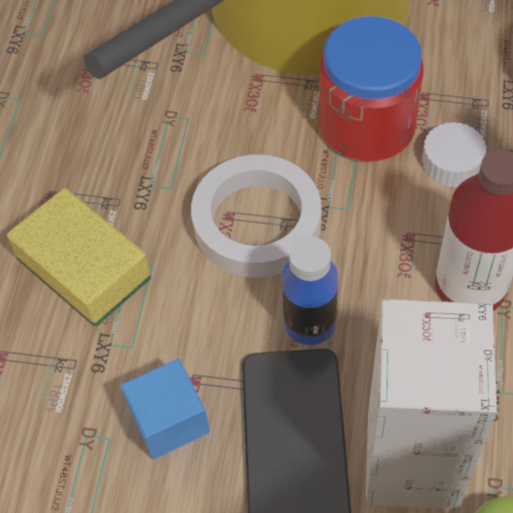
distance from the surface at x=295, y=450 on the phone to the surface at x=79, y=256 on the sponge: 23 cm
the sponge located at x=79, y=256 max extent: 10.4 cm
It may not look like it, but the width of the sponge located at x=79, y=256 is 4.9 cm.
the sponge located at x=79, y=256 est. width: 4.9 cm
